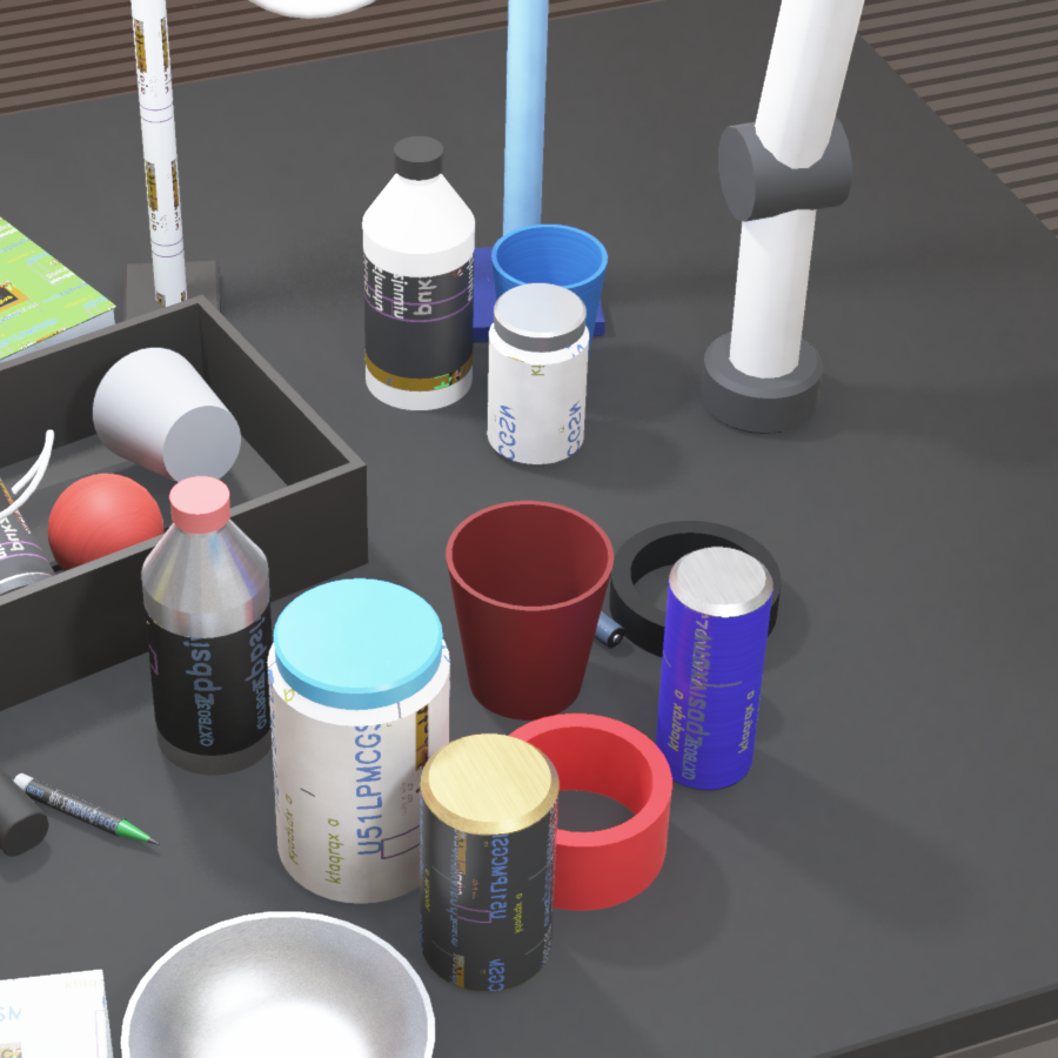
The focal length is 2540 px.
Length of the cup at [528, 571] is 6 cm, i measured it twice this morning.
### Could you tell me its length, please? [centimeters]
6

